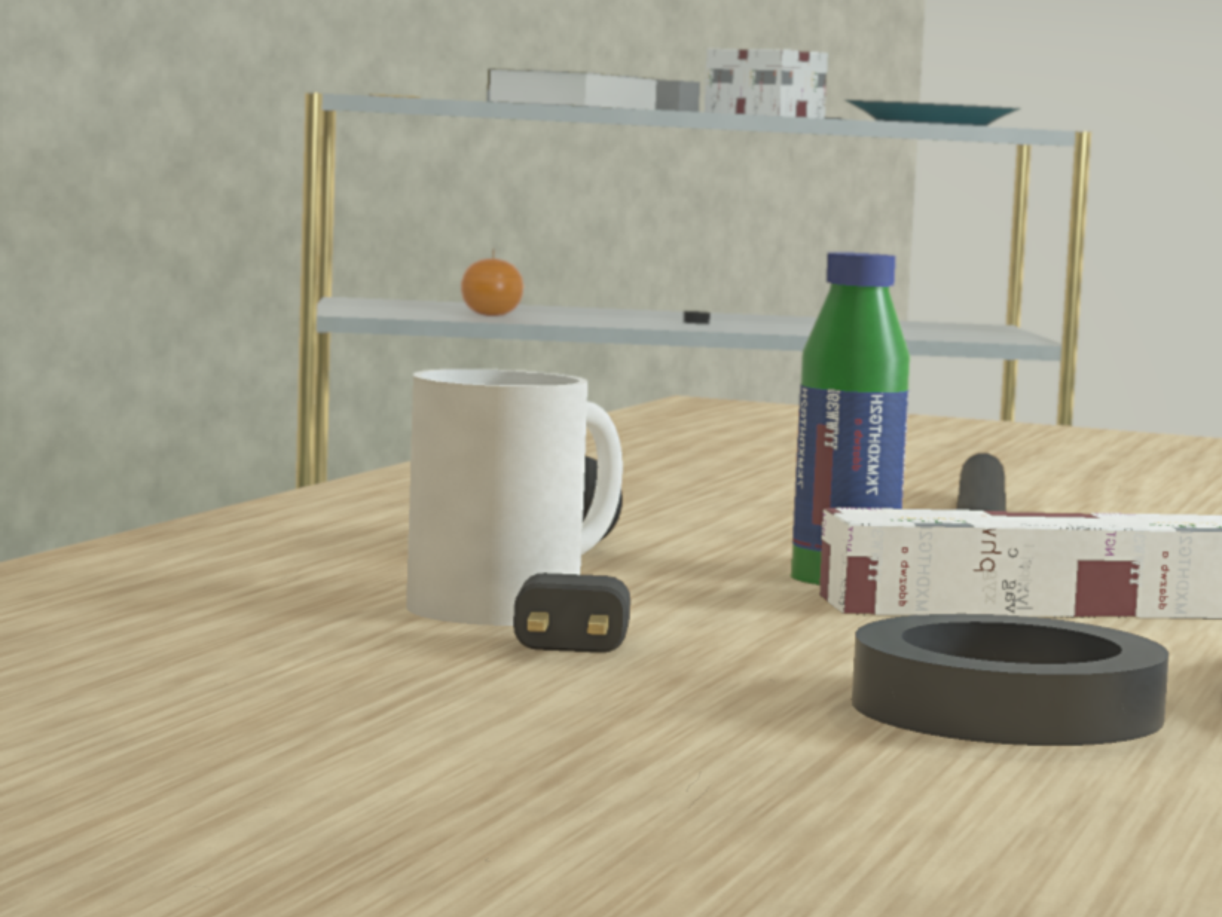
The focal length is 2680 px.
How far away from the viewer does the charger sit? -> ~38.9 inches
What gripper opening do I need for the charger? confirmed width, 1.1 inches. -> 1.1 inches
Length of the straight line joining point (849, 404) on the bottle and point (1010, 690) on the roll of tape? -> ~11.6 inches
